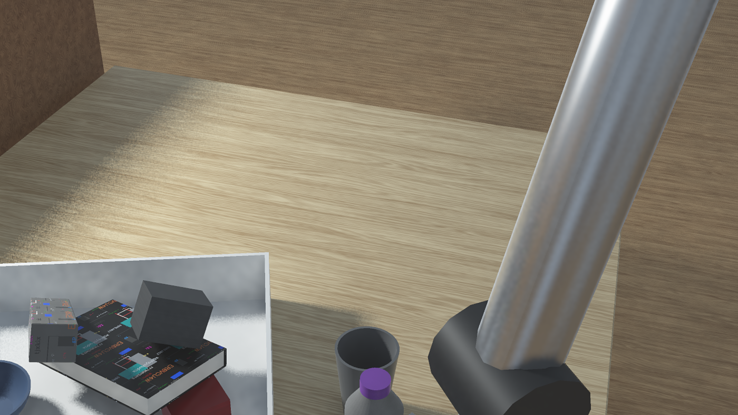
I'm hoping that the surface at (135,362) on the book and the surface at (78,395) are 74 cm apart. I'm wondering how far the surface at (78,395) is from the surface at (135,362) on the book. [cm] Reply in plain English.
The Euclidean distance from the surface at (135,362) on the book to the surface at (78,395) measures 9.9 cm.

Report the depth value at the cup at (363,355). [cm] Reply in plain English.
In camera coordinates, the cup at (363,355) has a depth of 97.8 cm.

